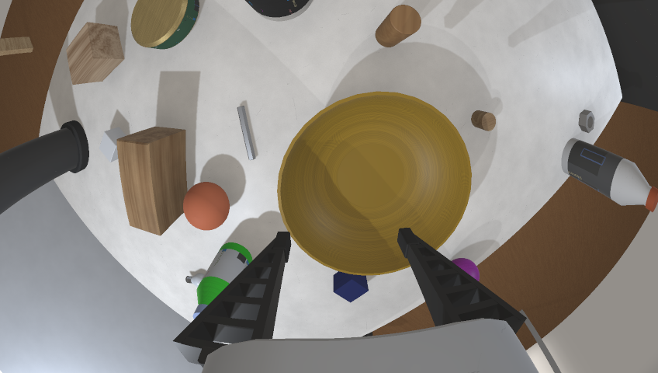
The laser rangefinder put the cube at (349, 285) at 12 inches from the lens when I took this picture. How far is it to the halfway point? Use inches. 6 inches
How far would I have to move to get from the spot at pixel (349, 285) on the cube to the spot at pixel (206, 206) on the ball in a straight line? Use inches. around 8.1 inches
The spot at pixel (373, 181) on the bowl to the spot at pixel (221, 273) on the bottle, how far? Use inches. around 8.5 inches
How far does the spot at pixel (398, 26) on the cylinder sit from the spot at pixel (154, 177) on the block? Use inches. around 10.7 inches
